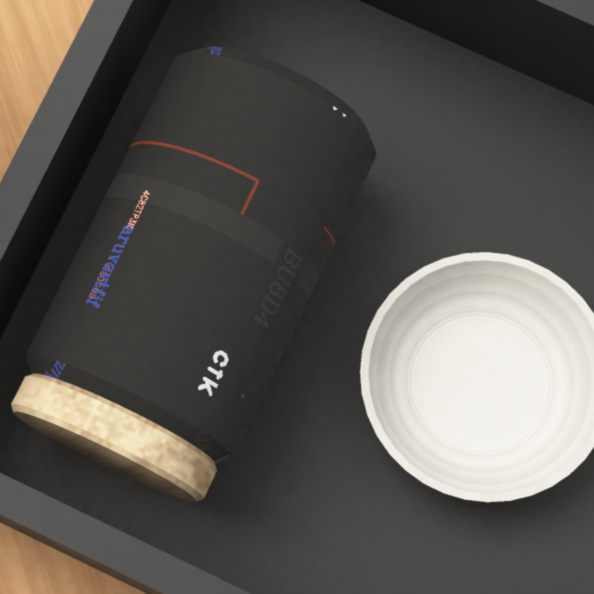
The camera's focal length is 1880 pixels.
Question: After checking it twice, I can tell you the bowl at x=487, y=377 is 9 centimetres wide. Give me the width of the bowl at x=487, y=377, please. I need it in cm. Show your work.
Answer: True span ≈ 9.0 cm, as given
Answer: 9.0 cm
